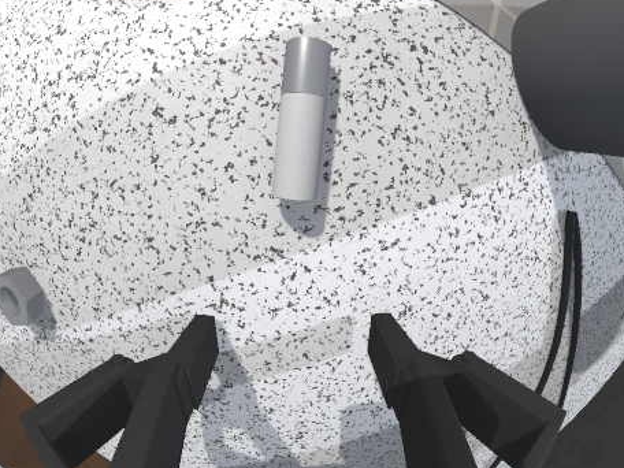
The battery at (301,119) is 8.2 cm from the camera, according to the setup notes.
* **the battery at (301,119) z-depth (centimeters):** 8.2
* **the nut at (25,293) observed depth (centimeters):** 8.8
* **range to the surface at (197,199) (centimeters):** 9.9
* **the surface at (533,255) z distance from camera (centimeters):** 12
